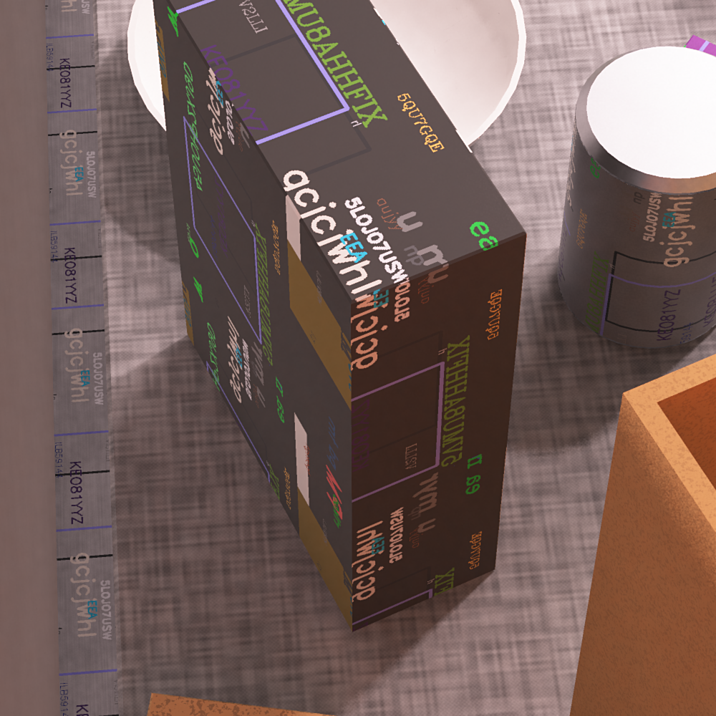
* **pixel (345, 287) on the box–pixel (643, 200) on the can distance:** 20.4 centimetres
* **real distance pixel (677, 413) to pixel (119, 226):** 36.9 centimetres
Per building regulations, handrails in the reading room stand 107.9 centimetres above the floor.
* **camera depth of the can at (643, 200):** 89.5 centimetres
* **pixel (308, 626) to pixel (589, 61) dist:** 31.2 centimetres
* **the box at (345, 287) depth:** 72.8 centimetres
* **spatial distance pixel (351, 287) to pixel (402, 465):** 10.9 centimetres
